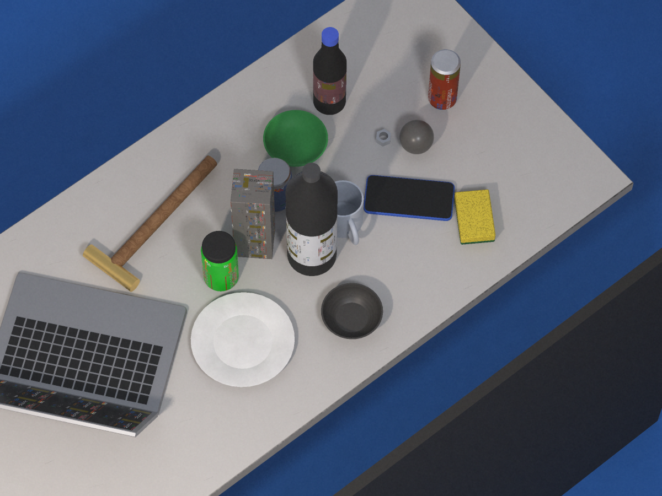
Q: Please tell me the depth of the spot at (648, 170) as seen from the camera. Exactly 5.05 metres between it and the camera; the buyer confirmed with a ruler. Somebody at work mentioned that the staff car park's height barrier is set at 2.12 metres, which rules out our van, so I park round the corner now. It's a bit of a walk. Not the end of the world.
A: 5.05 metres
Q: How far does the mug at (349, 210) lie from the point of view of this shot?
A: approx. 4.14 metres
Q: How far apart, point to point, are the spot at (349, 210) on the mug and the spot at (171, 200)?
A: approx. 0.32 metres
